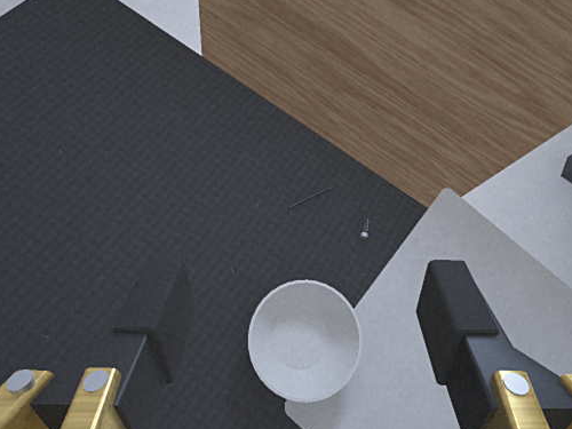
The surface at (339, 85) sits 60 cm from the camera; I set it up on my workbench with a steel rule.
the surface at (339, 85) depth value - 60 cm
